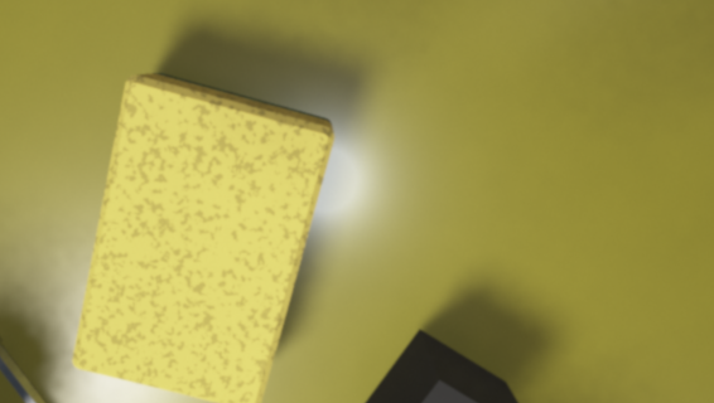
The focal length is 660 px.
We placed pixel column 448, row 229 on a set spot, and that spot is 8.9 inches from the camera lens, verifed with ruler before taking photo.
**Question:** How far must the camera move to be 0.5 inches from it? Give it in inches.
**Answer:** 8.4 inches

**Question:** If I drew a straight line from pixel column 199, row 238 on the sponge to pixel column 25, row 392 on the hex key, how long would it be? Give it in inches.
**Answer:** about 3.8 inches

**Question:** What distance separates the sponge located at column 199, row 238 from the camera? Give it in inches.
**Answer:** about 7.5 inches

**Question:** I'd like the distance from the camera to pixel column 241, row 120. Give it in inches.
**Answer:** about 7.2 inches

